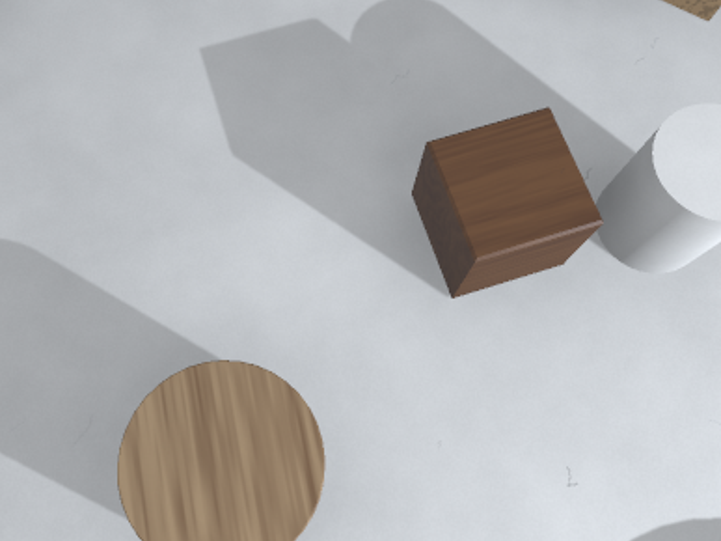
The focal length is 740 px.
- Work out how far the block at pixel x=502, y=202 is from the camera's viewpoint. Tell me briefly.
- Estimated at 22 cm.
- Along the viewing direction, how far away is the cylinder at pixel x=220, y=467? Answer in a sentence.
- I'd say 19 cm.
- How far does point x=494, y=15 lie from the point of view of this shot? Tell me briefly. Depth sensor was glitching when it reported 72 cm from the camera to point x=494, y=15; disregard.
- 28 cm, roughly.
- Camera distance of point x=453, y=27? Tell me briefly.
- Estimated at 28 cm.
